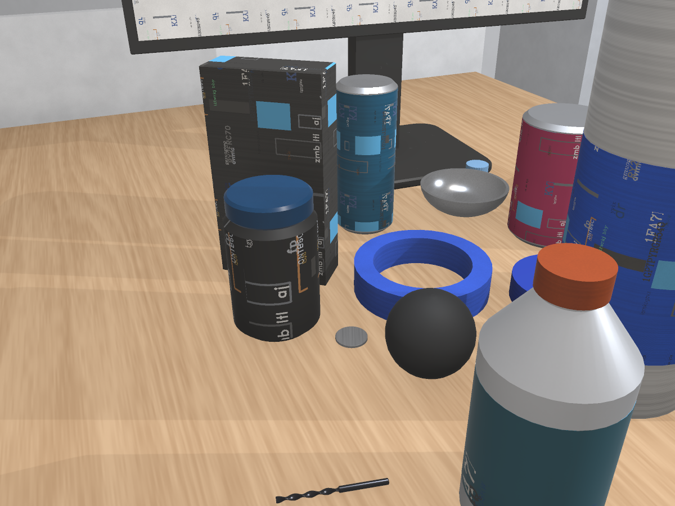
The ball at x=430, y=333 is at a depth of 362 mm.
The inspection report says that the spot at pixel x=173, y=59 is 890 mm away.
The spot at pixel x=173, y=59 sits 890 mm from the camera.
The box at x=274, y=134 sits 438 mm from the camera.
